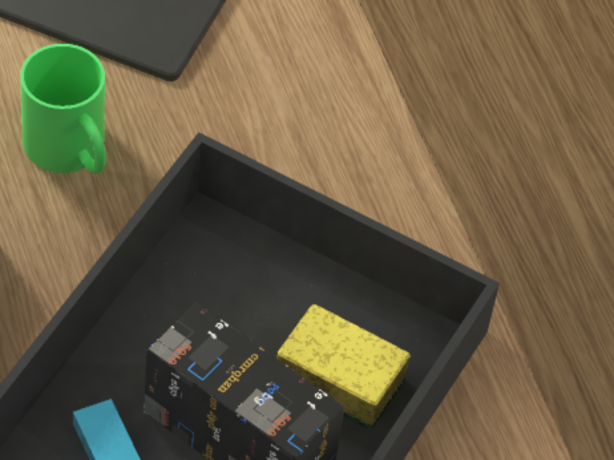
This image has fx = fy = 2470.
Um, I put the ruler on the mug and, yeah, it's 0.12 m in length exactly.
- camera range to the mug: 2.28 m
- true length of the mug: 0.12 m
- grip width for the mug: 0.08 m
